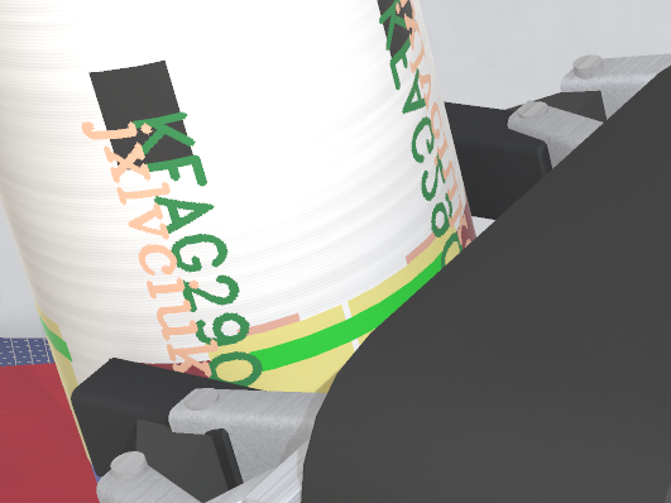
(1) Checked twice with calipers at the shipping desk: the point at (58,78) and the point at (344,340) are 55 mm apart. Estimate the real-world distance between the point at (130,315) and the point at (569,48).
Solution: 2931 mm
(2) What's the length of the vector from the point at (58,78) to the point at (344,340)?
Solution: 55 mm
